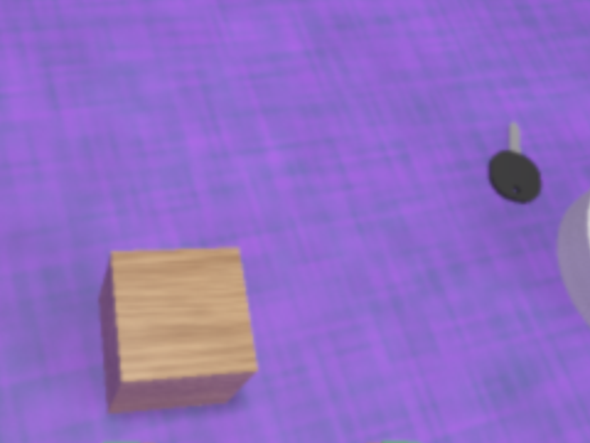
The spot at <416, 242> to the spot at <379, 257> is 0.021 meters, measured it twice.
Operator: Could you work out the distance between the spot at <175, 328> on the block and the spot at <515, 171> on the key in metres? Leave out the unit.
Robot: 0.207
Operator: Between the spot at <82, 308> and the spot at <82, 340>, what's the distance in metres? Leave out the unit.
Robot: 0.013
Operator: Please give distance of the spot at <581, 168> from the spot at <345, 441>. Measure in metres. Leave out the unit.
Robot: 0.199
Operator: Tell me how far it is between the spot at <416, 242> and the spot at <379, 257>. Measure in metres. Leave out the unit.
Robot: 0.021
